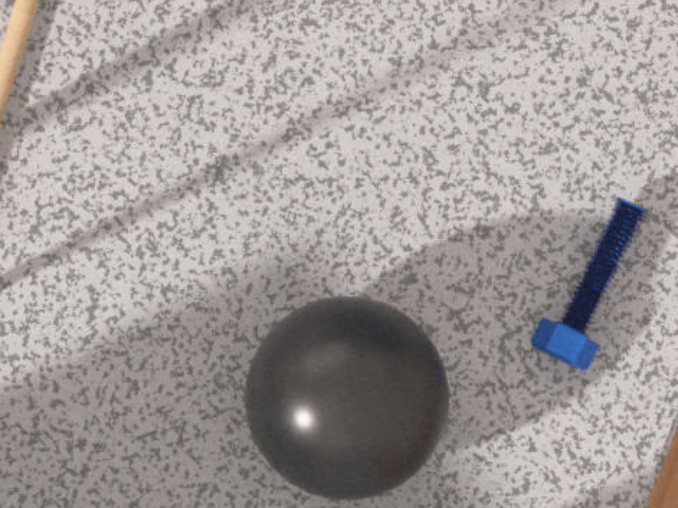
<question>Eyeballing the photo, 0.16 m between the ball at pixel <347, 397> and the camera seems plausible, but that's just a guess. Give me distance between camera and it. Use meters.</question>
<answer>1.43 m</answer>
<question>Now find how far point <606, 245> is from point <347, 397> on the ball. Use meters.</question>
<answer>0.1 m</answer>
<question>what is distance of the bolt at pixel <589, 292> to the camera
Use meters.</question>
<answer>1.48 m</answer>
